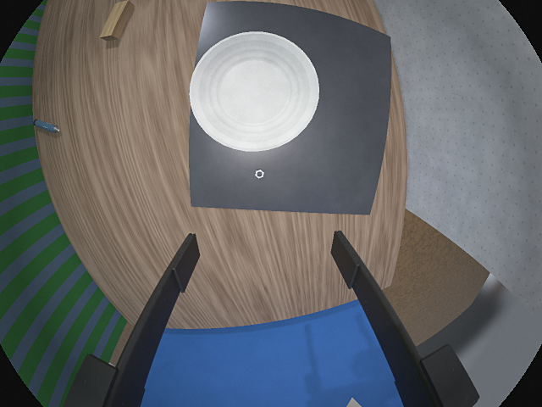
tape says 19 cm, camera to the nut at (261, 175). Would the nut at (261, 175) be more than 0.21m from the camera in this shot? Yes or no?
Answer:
no
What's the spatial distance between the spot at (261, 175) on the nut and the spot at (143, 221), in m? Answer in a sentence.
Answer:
From the spot at (261, 175) on the nut to the spot at (143, 221) it is 0.161m.
